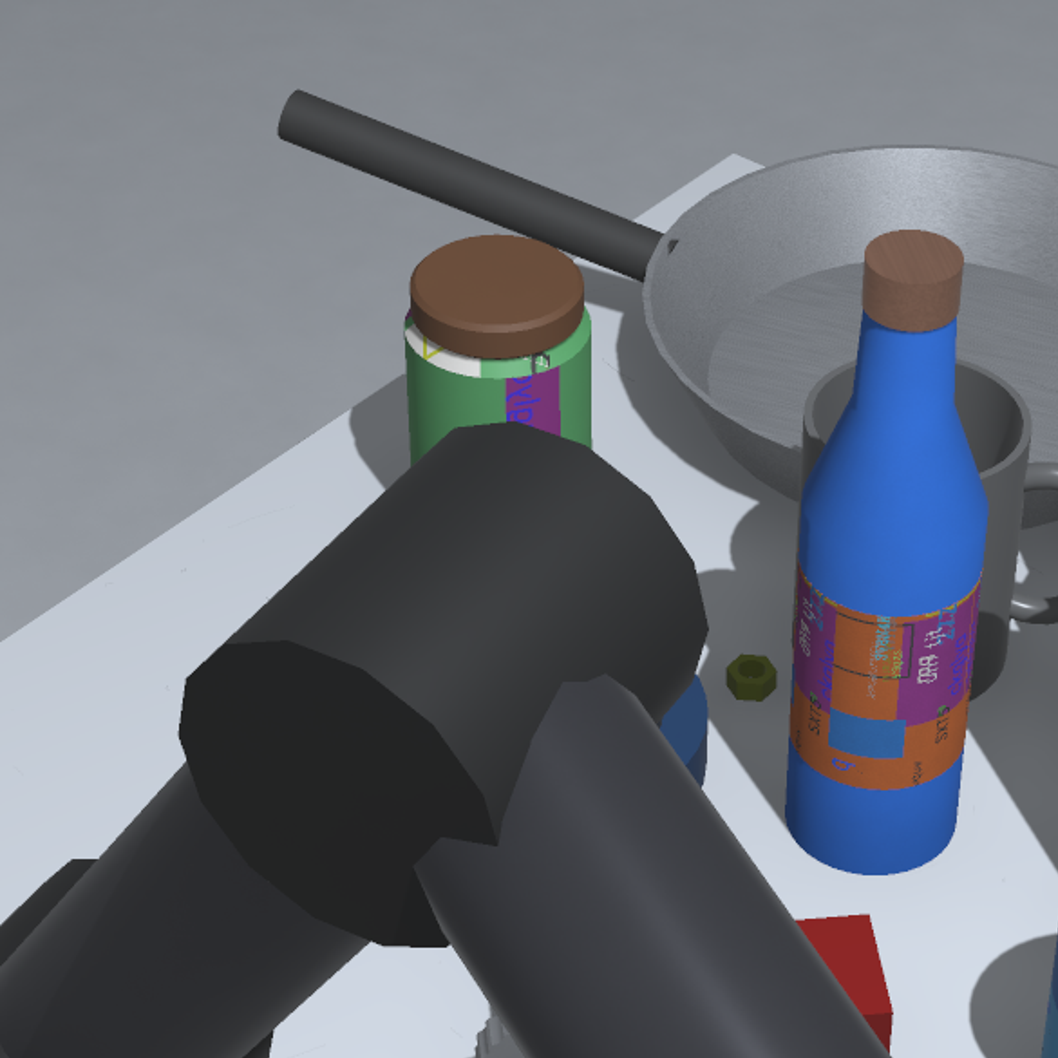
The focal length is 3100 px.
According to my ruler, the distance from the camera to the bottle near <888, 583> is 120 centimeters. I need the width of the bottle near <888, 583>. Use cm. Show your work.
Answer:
Distance from the camera = 120.0 cm (given)
Opposite edges: (800, 547), (983, 557)
Size in the image = √((983 - 800)² + (557 - 547)²) = 183 px
Actual size = distance from the camera · size in the image / focal length = 120.0 · 183 / 3100 = 7.1 cm
